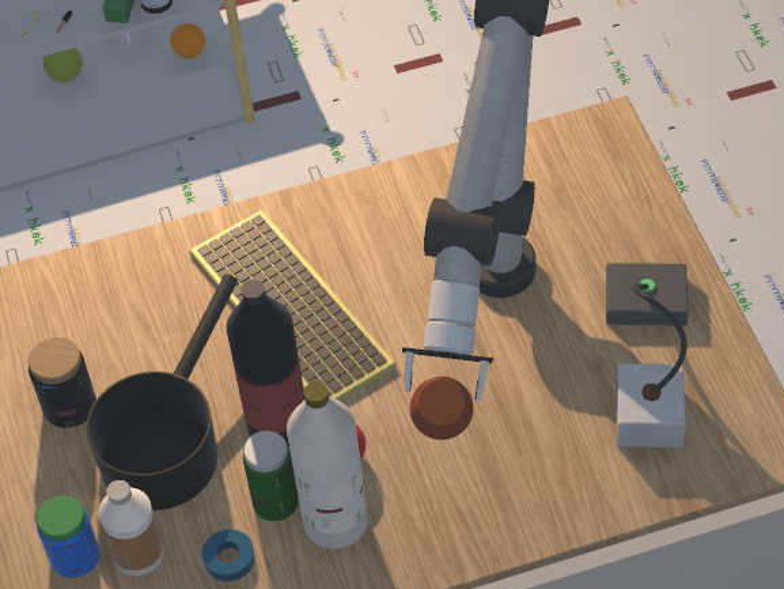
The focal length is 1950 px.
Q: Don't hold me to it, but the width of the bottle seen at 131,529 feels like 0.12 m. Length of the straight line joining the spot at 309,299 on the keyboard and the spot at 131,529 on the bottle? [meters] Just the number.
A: 0.5
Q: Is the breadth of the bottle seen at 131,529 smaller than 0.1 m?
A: yep
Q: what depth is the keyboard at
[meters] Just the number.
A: 2.86
